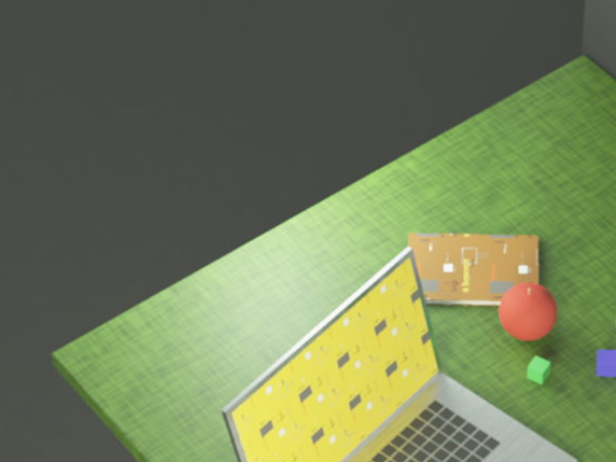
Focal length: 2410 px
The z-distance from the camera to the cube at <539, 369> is 3.21 metres.
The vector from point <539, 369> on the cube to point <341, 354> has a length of 0.31 metres.
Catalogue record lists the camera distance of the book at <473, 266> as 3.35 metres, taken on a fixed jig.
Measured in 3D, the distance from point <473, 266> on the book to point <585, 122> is 0.34 metres.
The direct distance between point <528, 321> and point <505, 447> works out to 0.19 metres.
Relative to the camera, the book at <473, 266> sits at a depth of 3.35 metres.
